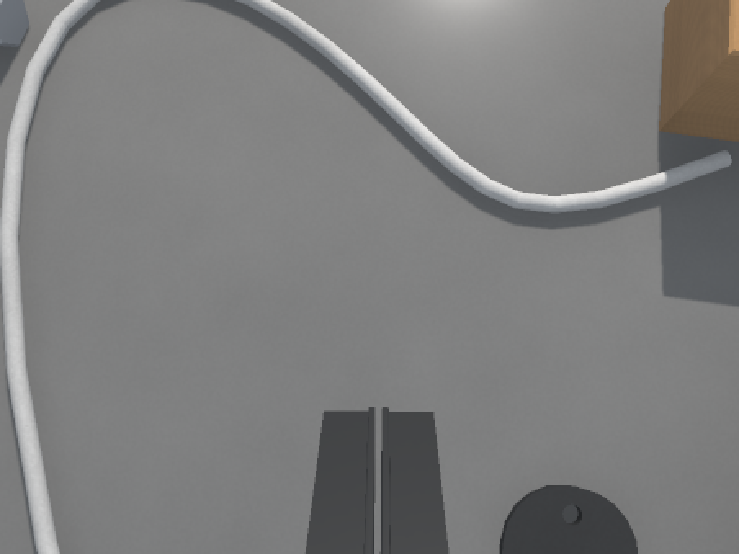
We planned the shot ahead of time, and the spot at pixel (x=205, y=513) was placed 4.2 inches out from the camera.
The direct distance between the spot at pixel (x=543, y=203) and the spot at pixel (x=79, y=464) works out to 3.6 inches.
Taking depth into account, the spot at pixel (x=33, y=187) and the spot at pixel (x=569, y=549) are 4.4 inches apart.
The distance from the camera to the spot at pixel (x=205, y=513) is 4.2 inches.
